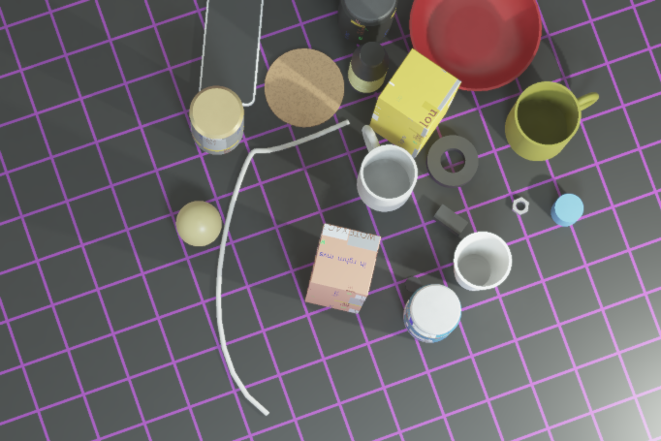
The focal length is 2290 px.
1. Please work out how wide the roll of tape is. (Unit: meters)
0.07
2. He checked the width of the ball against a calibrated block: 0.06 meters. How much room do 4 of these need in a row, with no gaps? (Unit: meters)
0.24
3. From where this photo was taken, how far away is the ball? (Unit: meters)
3.09
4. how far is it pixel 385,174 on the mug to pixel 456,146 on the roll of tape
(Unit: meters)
0.11
